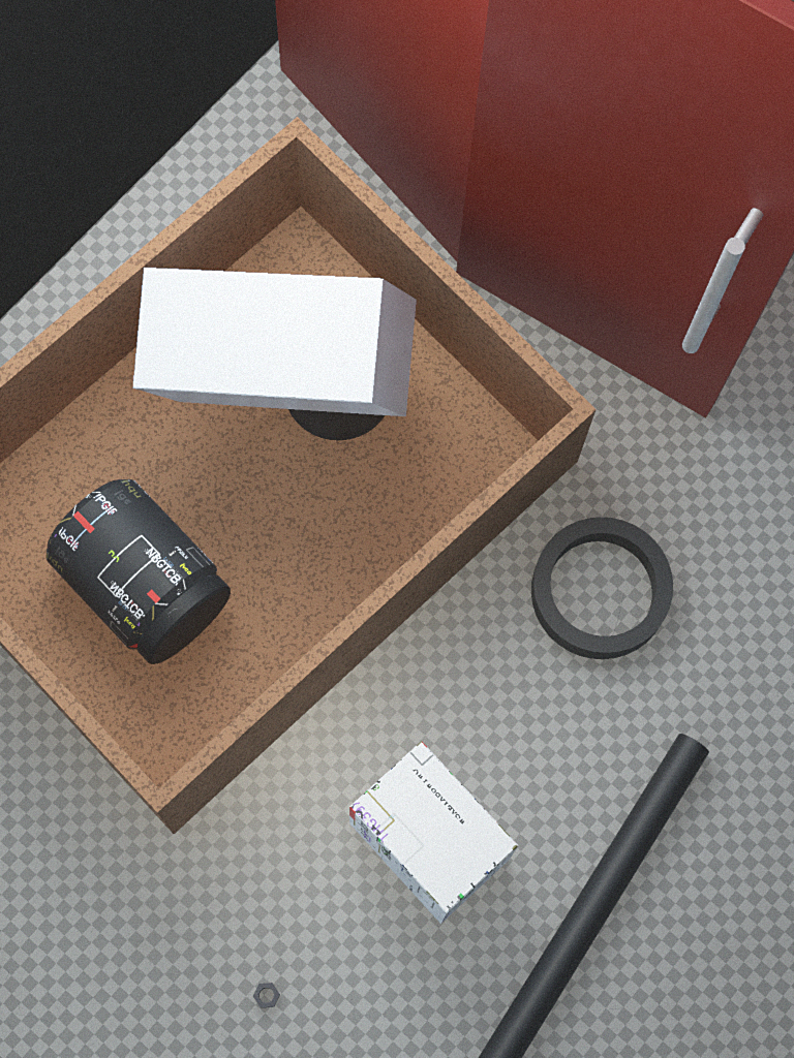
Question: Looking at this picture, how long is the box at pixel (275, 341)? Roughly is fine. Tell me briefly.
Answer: About 0.2 meters, I think.

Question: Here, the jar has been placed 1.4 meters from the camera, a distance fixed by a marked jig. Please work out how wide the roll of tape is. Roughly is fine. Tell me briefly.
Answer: 0.1 meters

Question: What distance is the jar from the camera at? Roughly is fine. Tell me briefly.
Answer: 1.4 meters, as you mentioned.

